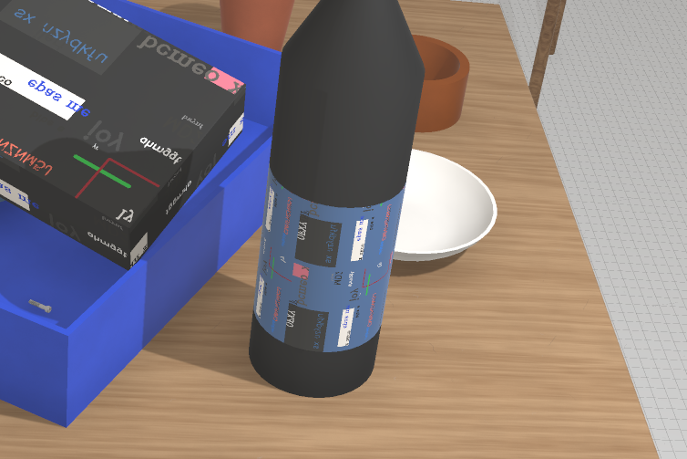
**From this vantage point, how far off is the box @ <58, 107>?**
1.018 m.

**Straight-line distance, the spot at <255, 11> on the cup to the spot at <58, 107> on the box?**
0.3 m.

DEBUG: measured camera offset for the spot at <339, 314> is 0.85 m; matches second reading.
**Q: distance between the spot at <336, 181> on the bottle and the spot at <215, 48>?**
0.357 m.

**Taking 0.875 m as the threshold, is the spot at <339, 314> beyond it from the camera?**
No.

